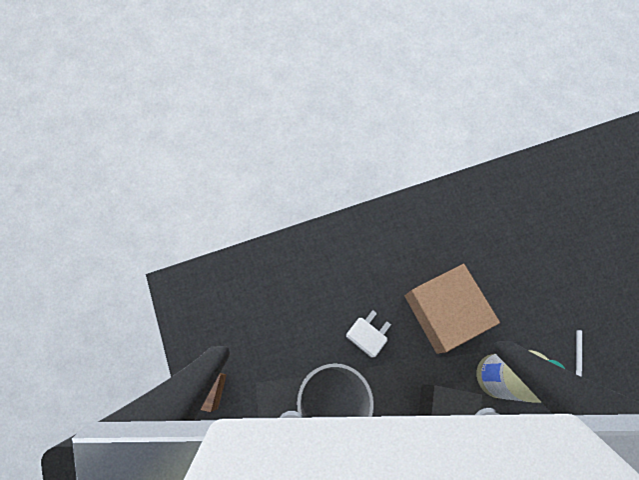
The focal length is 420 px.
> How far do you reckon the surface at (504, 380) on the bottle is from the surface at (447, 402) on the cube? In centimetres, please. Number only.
6.4
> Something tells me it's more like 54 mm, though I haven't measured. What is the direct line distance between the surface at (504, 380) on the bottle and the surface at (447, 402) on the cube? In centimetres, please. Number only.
6.4
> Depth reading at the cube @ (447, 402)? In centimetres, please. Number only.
45.1
